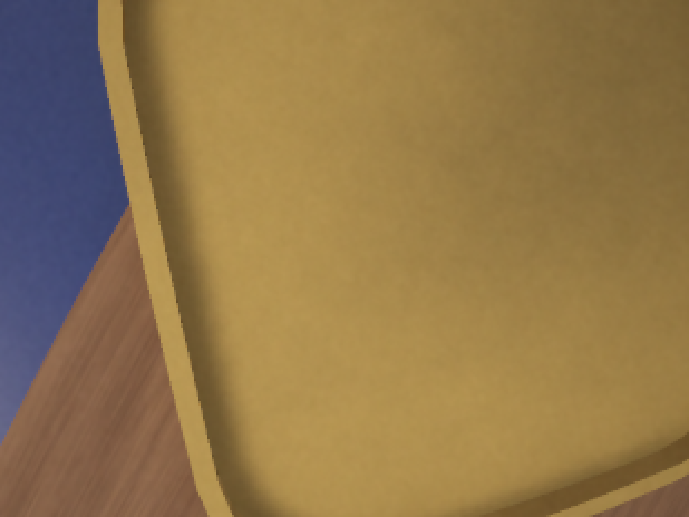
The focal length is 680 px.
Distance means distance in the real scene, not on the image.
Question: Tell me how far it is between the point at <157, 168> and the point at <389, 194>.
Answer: about 80 millimeters

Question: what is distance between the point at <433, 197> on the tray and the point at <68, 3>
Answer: about 145 millimeters

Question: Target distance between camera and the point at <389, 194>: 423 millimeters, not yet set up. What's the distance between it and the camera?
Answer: about 238 millimeters

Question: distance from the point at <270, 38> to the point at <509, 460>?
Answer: about 184 millimeters

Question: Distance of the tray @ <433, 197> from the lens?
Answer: about 243 millimeters

